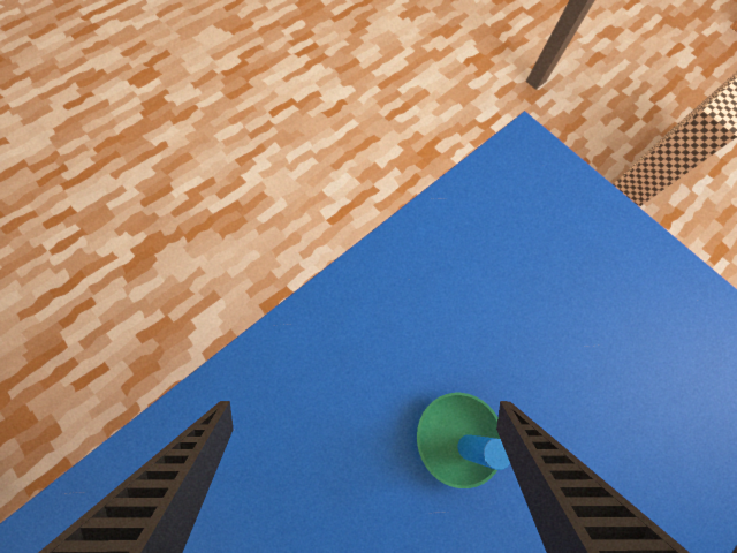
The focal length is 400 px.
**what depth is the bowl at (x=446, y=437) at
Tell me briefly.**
Around 44 cm.

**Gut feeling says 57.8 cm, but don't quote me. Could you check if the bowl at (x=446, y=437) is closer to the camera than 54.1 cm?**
Yes

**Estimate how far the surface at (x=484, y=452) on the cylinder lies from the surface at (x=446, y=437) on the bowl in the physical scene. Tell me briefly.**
Approximately 8.9 cm.

